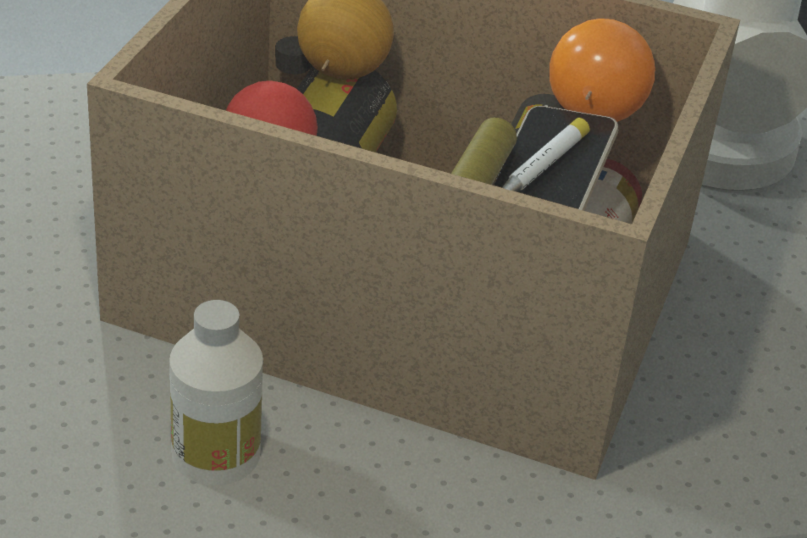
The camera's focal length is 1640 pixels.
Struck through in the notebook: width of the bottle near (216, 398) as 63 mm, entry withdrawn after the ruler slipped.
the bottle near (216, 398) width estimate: 61 mm
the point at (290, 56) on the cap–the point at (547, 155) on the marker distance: 257 mm
